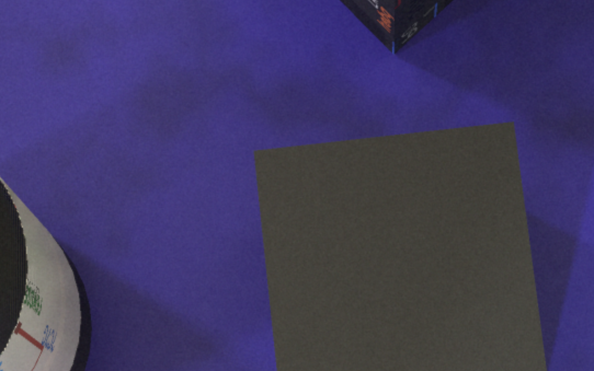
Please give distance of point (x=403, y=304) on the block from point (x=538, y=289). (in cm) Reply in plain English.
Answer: Close to 6.8 centimetres.
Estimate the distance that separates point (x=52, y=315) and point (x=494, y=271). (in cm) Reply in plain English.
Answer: Just about 8 centimetres.
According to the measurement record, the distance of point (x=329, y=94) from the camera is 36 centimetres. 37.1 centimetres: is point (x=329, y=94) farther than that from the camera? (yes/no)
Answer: No
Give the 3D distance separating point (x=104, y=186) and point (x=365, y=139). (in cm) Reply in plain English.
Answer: I get 7.4 centimetres.
